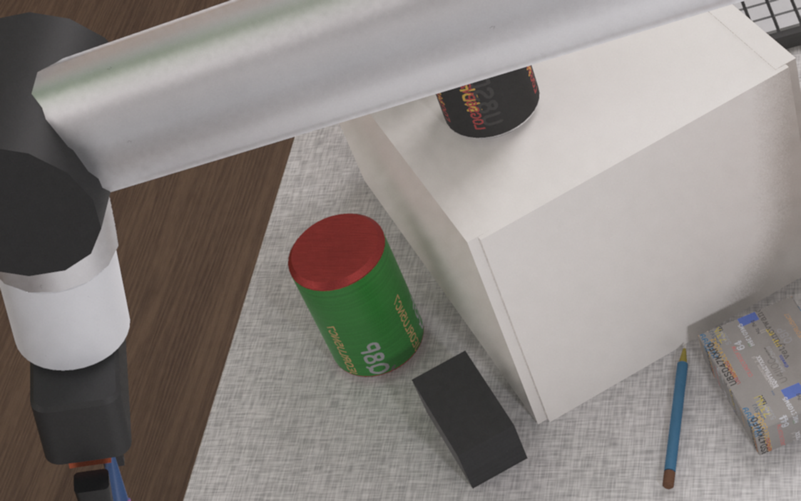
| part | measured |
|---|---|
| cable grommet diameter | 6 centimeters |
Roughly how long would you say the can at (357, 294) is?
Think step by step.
Distance: about 118.3 cm
Edge pixels: (320, 220), (395, 369)
Apparent size = sqrt((395 - 320)^2 + (369 - 220)^2) = 167 px
Focal length: about 1590 px
True size = distance * apparent size / focal length = 118.3 * 167 / 1590 = 12.4 cm
